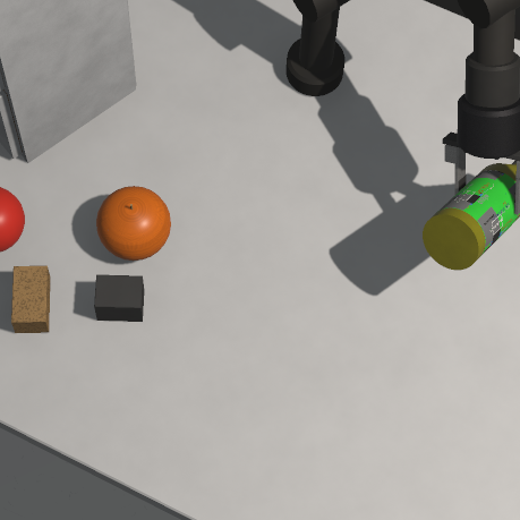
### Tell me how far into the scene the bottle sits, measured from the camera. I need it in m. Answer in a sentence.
The camera is 1.52 metres from the bottle.

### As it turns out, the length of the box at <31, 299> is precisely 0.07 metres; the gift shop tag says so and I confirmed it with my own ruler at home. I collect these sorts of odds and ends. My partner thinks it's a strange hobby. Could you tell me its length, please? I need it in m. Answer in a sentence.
It's 0.07 metres long.

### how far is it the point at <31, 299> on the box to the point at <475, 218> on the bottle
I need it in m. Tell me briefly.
0.47 metres

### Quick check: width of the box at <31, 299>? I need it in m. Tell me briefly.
0.04 metres wide.

